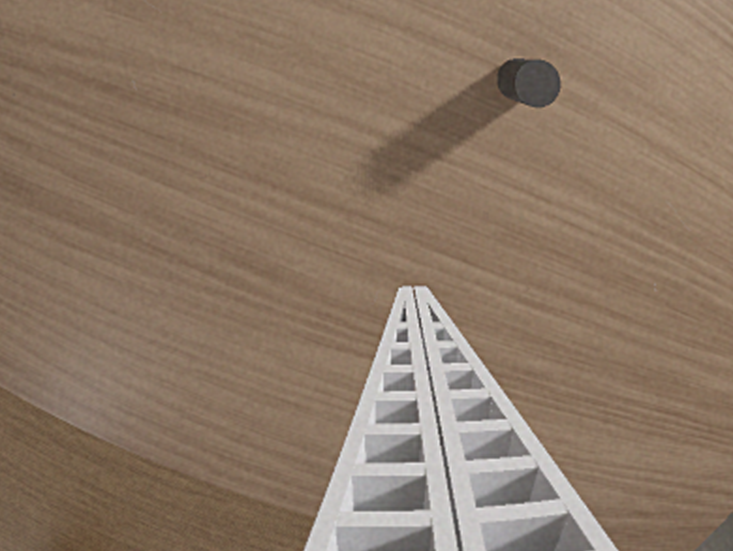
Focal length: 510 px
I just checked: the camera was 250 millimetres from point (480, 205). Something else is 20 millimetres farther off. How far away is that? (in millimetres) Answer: 270 millimetres
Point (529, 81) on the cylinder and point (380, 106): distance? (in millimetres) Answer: 72 millimetres
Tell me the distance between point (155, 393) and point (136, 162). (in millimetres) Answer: 152 millimetres
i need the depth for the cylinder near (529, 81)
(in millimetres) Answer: 192 millimetres
